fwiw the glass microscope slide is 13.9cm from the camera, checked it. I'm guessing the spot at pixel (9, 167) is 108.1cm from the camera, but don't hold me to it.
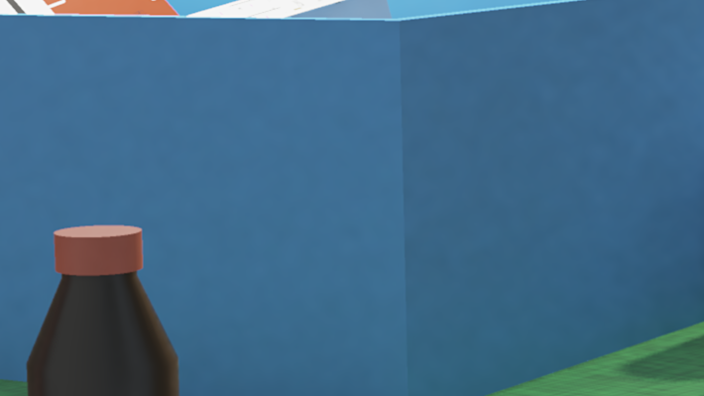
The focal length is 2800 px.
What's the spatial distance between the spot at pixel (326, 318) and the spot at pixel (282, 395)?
5.6cm
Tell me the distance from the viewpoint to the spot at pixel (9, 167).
167.1cm
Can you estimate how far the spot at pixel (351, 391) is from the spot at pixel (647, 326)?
28.7cm
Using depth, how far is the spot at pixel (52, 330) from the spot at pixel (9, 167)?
72.8cm
